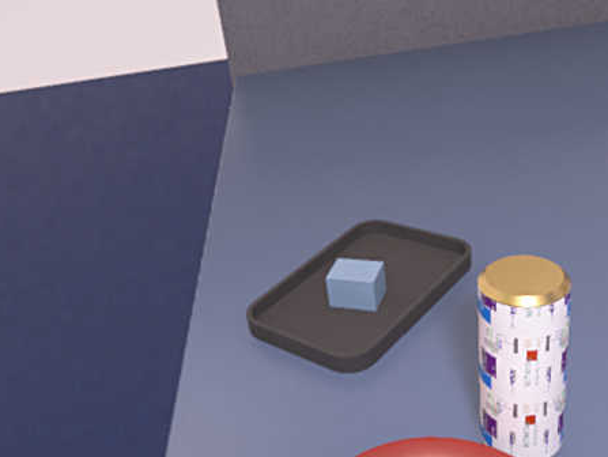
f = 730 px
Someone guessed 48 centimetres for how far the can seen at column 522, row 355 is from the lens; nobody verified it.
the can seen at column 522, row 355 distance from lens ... 43.1 centimetres
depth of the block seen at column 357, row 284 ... 63.8 centimetres
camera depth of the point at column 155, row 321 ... 221.9 centimetres
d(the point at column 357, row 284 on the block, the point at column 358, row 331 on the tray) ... 4.2 centimetres
